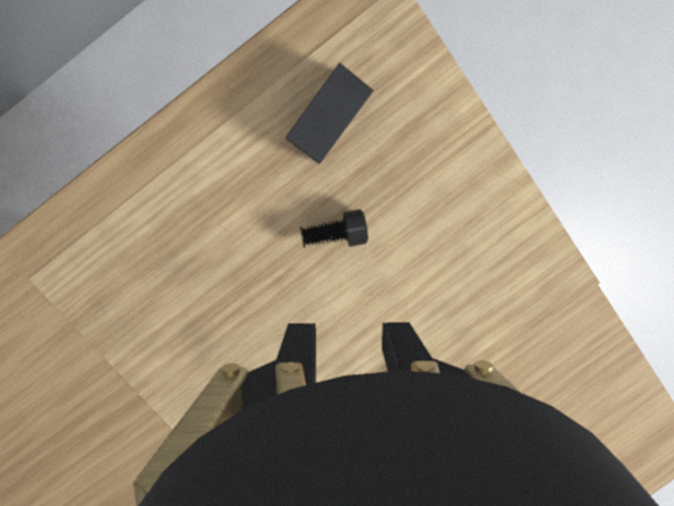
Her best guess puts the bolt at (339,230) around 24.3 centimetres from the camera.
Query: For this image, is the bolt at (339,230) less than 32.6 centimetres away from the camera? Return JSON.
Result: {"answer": false}
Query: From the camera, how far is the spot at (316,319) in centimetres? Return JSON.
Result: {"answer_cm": 46.5}
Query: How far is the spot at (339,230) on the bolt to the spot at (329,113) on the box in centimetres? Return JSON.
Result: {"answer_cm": 9.6}
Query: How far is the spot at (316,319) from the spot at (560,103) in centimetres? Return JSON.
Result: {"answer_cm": 101.1}
